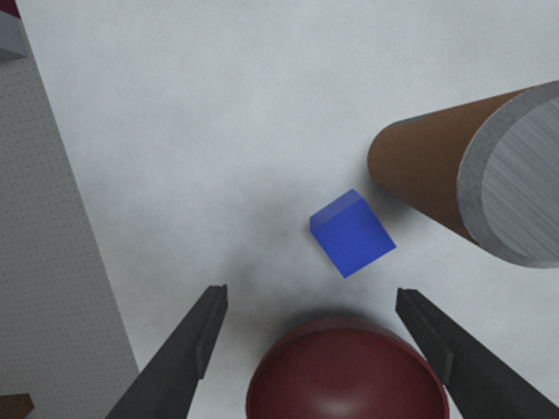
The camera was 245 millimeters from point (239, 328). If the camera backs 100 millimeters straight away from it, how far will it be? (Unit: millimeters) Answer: 345 millimeters
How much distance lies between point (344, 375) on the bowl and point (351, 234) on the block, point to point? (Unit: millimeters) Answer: 140 millimeters
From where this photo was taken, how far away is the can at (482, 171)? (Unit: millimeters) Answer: 76 millimeters
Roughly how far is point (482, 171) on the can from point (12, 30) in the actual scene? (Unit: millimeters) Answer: 1461 millimeters
